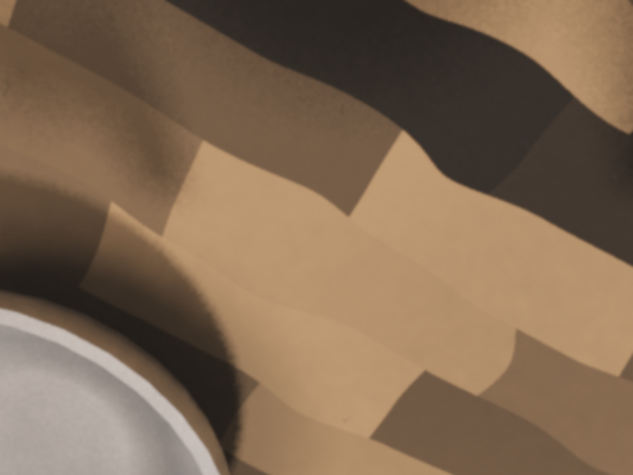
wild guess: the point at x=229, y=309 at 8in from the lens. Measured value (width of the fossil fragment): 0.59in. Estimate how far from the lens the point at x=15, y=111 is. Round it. 6in.
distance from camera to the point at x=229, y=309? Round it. 7in.
